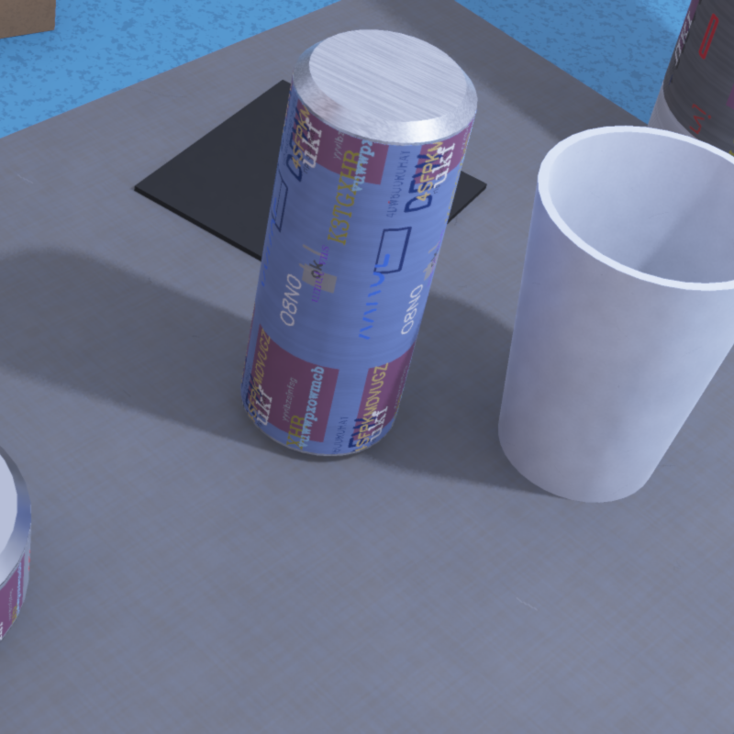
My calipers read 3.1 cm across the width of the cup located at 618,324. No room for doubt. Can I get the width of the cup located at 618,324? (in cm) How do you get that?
Physical size = 3.1 cm (your figure)
Answer: 3.1 cm
